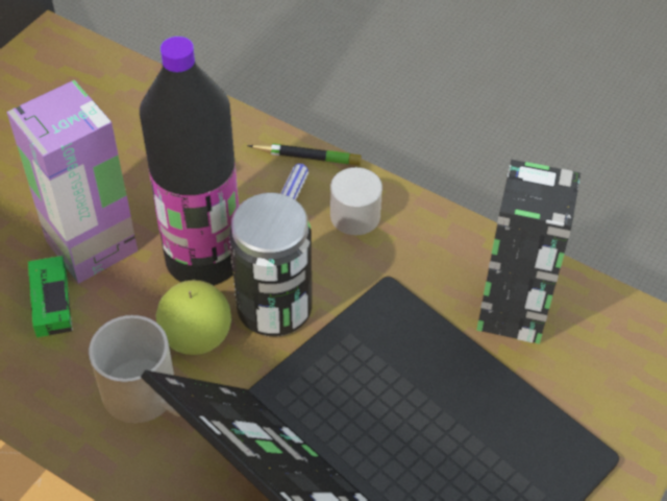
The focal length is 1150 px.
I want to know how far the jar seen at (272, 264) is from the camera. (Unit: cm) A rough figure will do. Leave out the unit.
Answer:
112
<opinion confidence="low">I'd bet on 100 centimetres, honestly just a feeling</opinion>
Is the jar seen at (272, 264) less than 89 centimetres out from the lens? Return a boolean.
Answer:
False
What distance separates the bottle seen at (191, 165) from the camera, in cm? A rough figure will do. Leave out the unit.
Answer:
111
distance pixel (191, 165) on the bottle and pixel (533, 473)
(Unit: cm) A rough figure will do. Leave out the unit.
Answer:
45
